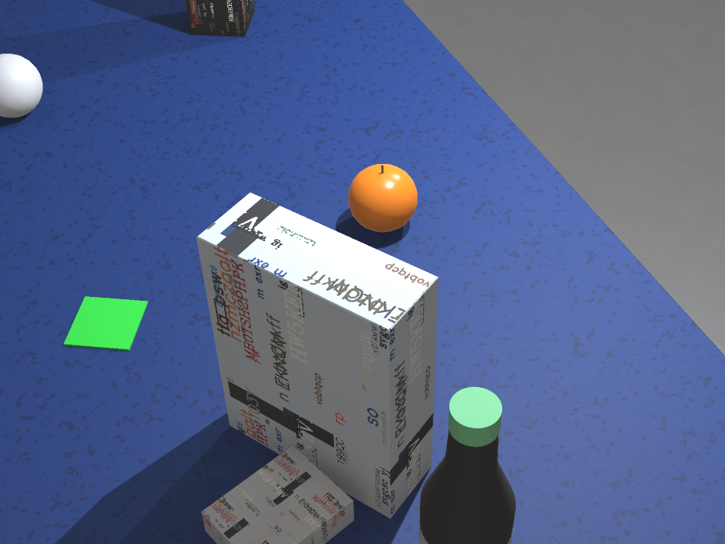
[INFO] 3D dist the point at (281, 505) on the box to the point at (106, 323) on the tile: 28.2 cm
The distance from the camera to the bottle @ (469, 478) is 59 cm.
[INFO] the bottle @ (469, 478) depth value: 59 cm
